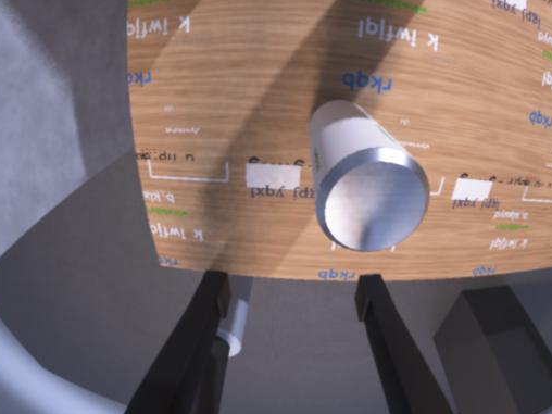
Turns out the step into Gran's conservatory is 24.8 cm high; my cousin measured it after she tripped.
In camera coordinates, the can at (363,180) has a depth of 10.9 cm.
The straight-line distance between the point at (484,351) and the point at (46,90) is 202 cm.
